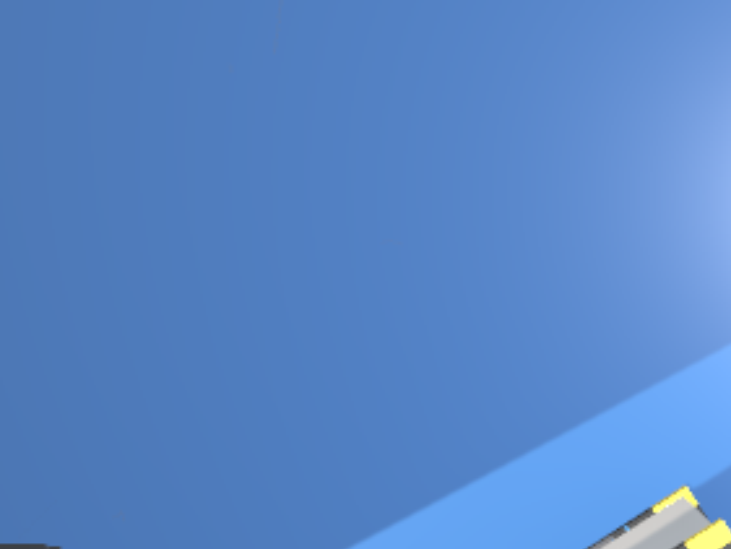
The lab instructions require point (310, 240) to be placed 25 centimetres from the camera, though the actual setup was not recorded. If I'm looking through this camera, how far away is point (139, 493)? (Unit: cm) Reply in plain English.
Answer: Looks like 20.7 centimetres.
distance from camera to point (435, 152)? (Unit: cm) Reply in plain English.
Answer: Estimated at 19.9 centimetres.
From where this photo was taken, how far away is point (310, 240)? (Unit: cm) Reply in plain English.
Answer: It's roughly 19.9 centimetres from the lens.
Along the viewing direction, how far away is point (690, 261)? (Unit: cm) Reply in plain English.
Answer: I'd say 21.4 centimetres.
